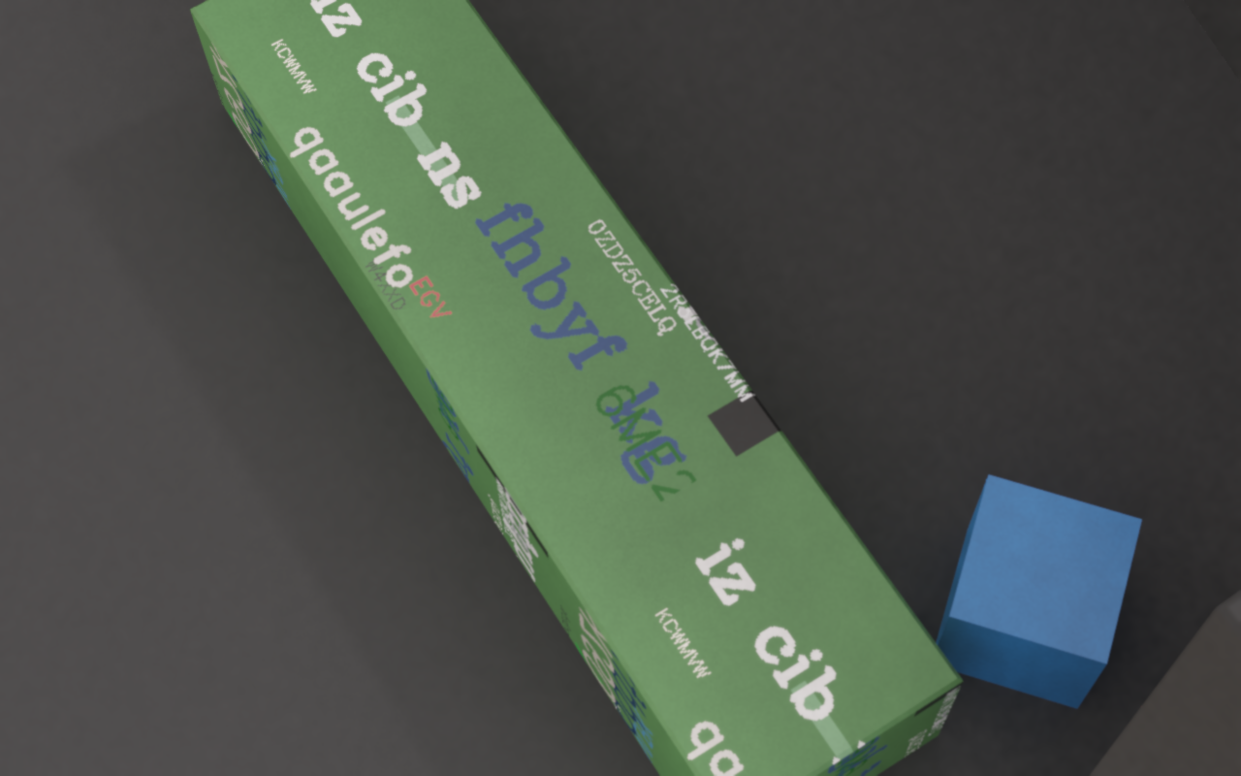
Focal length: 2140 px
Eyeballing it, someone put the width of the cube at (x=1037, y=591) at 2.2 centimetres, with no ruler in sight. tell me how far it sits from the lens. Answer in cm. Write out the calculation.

Actual size ≈ 3.0 cm
Edge pixels: (956, 569), (1117, 616)
Apparent size = √((1117 - 956)² + (616 - 569)²) = 168 px
Depth = focal length × actual size / apparent size = 2140 × 3.0 / 168 = 38.2 cm
